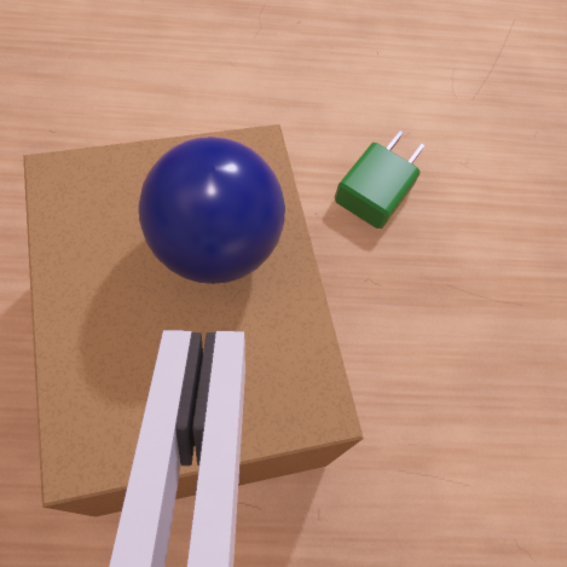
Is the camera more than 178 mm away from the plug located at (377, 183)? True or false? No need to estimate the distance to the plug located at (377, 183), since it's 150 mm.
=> False
